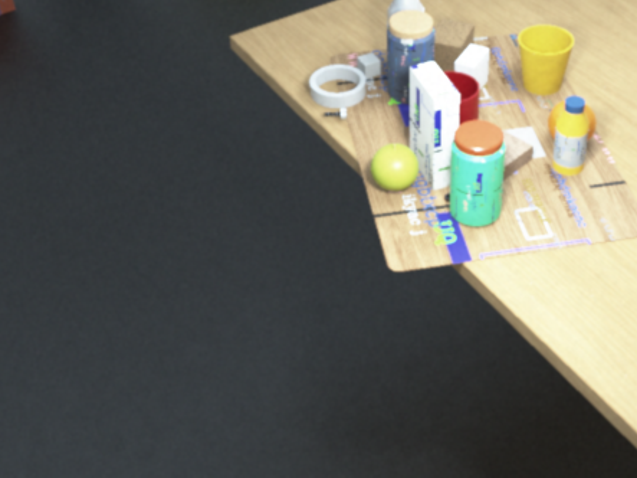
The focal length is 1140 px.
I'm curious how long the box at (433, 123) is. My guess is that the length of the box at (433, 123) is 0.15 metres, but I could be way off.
around 0.19 metres

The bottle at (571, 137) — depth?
The bottle at (571, 137) sits about 1.69 metres away.

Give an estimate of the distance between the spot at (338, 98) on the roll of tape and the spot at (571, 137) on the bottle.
The distance is about 0.4 metres.

